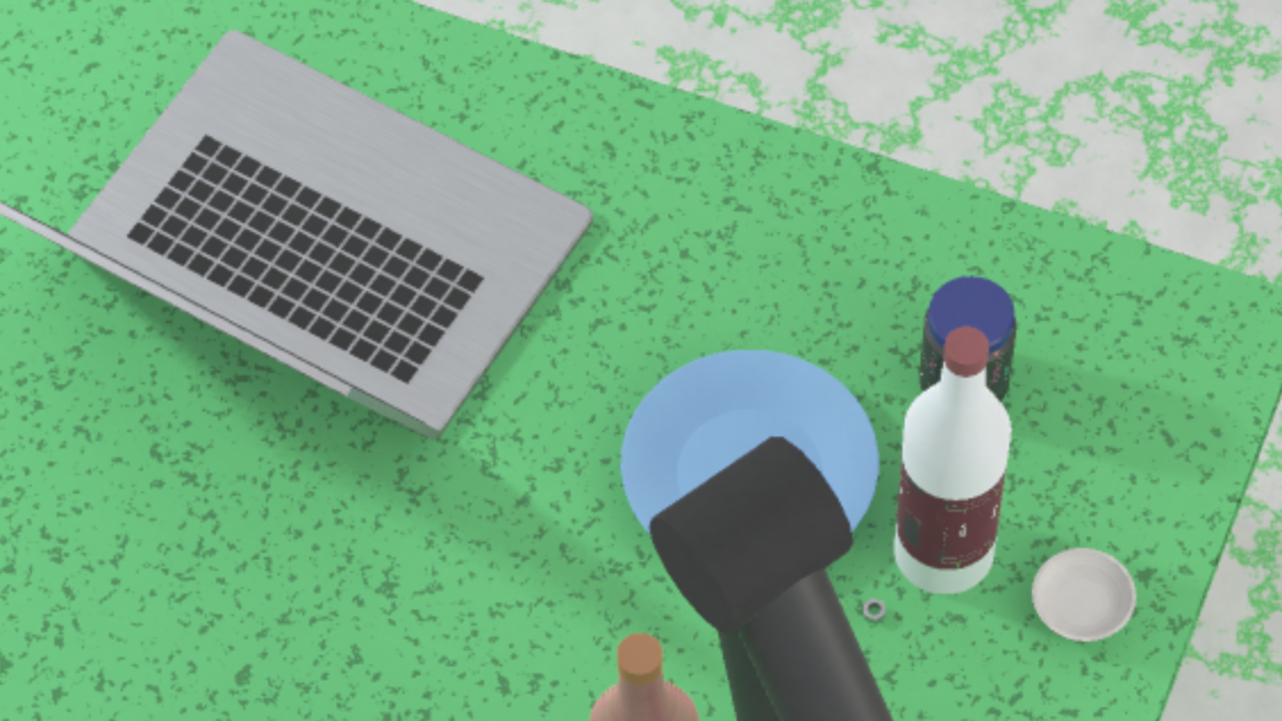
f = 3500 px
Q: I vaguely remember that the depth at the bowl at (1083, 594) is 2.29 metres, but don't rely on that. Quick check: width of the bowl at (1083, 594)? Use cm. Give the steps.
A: Depth: about 263.0 cm
Endpoints: (1049, 560), (1118, 629)
Size in the image = sqrt((1118 - 1049)^2 + (629 - 560)^2) = 98 px
Real size = depth * size in the image / focal length = 263.0 * 98 / 3500 = 7.4 cm
